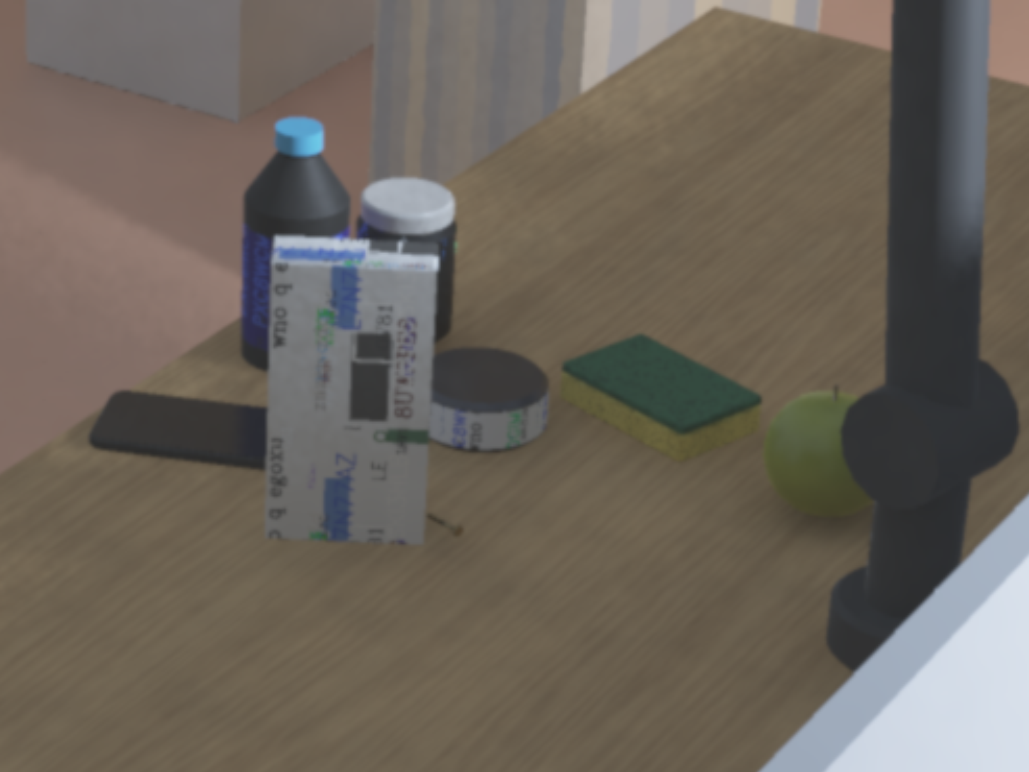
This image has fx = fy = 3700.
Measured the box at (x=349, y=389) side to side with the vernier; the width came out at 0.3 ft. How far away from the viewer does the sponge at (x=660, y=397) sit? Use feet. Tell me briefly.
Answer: 7.6 ft.
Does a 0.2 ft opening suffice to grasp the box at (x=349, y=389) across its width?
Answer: no
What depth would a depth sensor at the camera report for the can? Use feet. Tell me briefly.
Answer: That's 7.5 ft.
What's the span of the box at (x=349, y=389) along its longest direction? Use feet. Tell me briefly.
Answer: 0.6 ft end to end.
